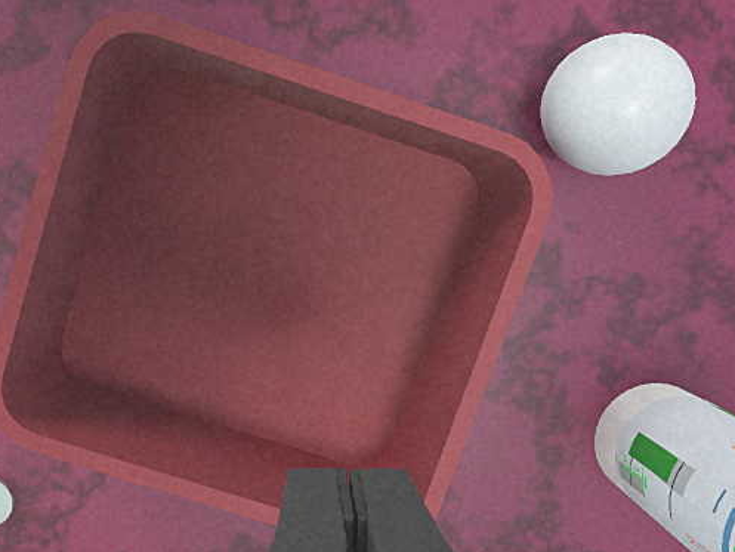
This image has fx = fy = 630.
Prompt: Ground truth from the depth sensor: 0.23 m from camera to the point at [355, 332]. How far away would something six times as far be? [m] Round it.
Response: 1.38 m

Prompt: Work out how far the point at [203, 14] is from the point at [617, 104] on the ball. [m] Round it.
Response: roughly 0.14 m

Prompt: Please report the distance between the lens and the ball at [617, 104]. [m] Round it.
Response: roughly 0.19 m

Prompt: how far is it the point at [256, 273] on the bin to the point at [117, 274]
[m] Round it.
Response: roughly 0.05 m

